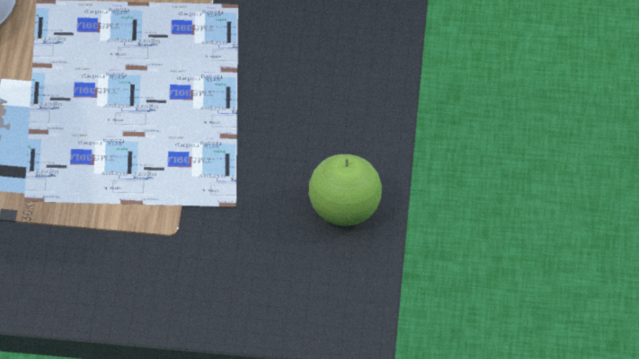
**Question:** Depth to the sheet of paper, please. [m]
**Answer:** 4.42m

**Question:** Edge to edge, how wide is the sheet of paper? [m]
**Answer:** 0.21m

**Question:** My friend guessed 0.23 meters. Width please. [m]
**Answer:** 0.21m

